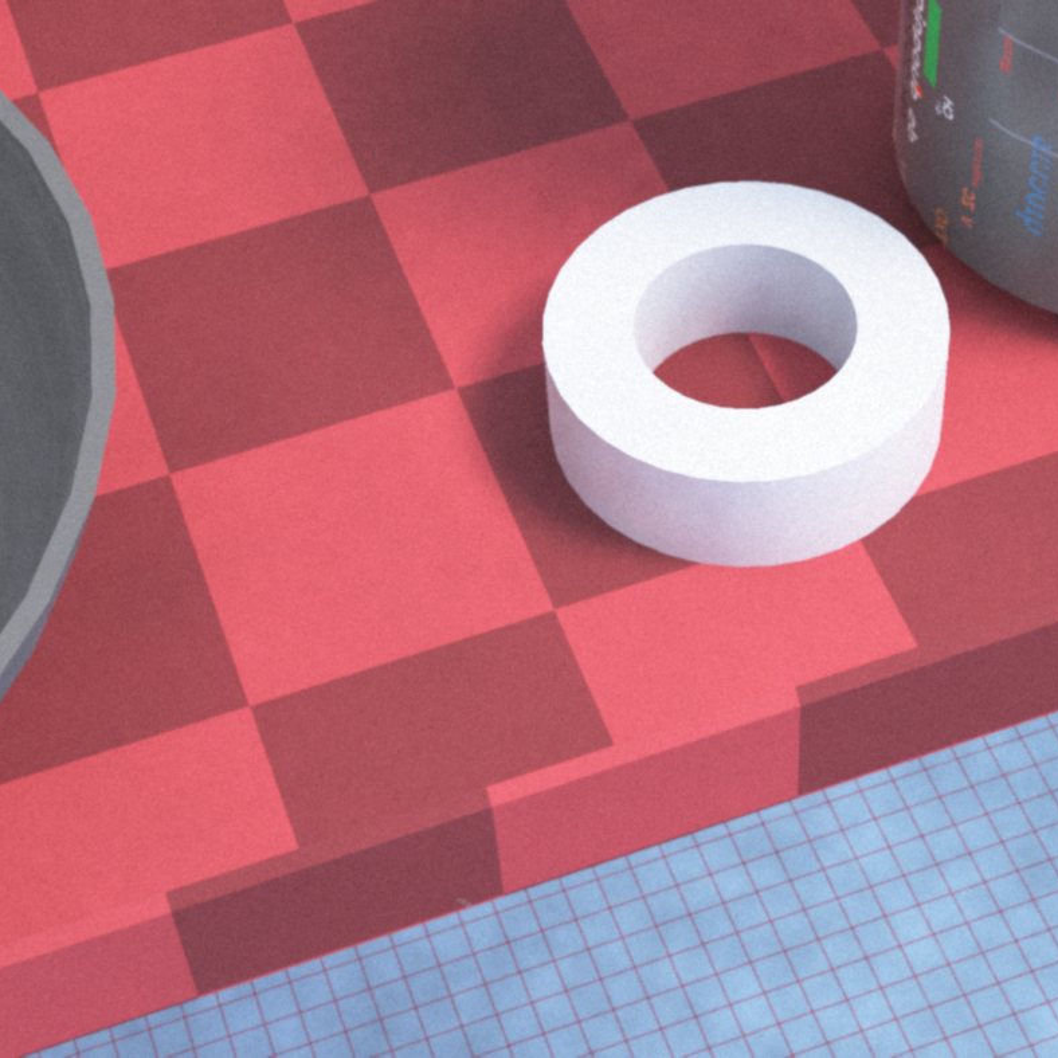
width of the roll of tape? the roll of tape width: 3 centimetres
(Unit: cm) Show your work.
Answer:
Real span ≈ 3.0 cm (your figure)
There's nothing to calculate: the width is 3.0 cm.
